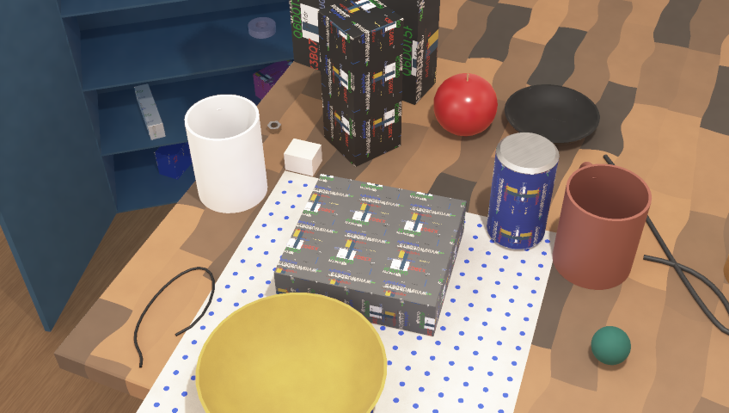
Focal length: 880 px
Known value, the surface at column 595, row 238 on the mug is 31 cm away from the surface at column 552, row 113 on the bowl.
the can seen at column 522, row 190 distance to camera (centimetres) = 93
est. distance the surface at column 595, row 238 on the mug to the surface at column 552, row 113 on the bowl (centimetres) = 31
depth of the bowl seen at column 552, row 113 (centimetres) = 117
